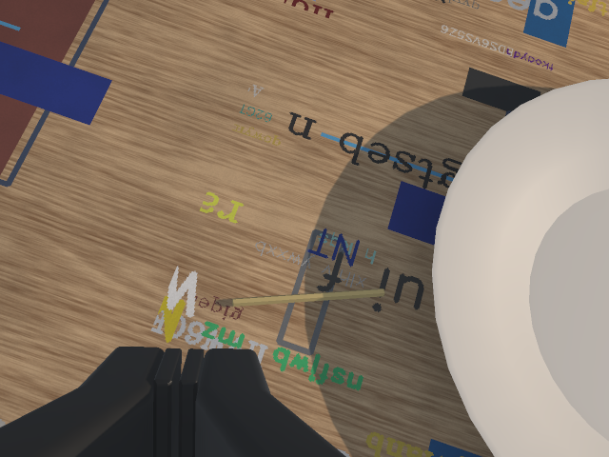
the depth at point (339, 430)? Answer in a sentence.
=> The distance between the lens and point (339, 430) is 13.6 in.
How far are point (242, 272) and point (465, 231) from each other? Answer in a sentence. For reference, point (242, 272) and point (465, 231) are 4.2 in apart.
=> Point (242, 272) and point (465, 231) are 4.2 in apart.
